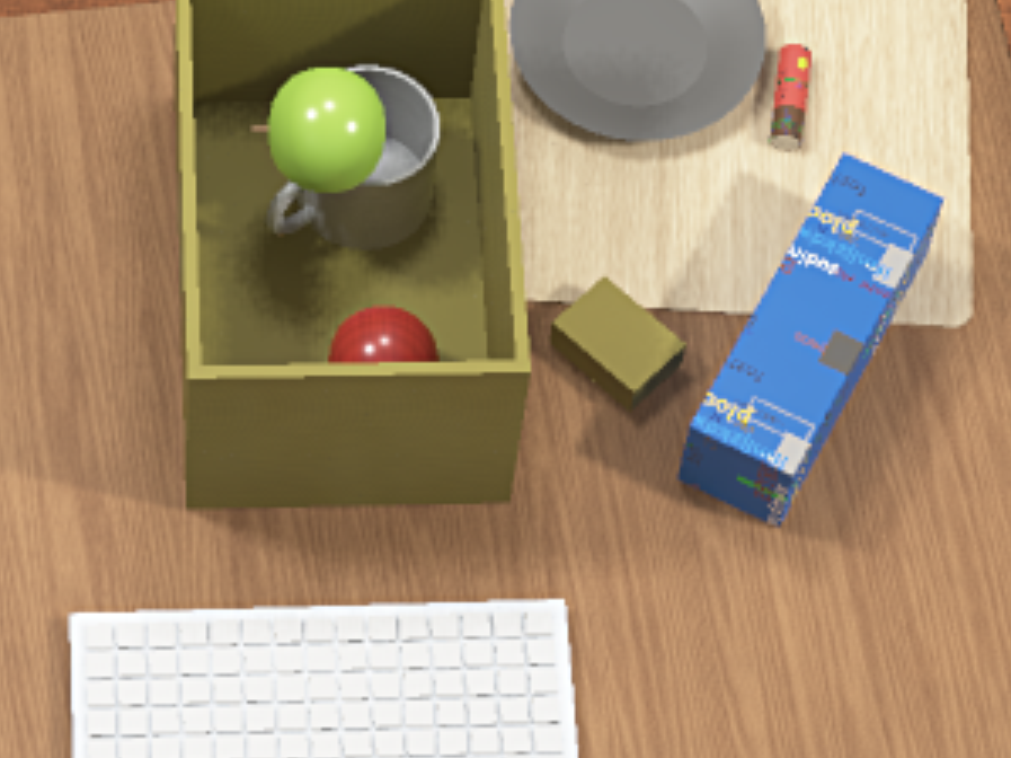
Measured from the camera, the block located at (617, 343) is 2.68 m away.
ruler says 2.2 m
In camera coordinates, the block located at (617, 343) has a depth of 2.2 m.
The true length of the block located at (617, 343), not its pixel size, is 0.06 m.
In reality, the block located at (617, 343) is 0.04 m wide.
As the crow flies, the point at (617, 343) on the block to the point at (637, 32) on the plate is 0.2 m.
